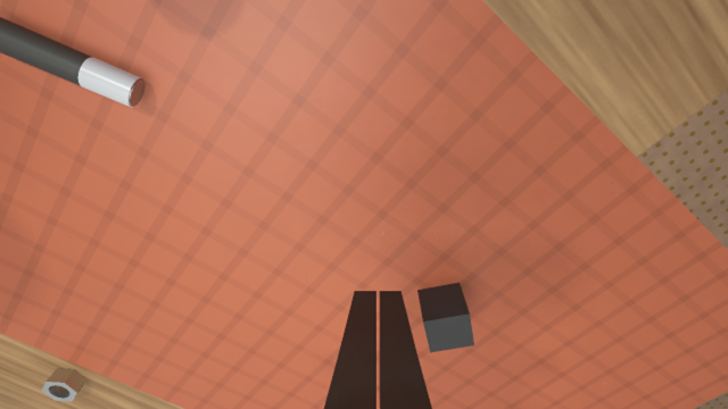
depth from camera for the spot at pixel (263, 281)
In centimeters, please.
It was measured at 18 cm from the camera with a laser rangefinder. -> 18
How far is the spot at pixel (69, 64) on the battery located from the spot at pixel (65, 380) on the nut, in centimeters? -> 18
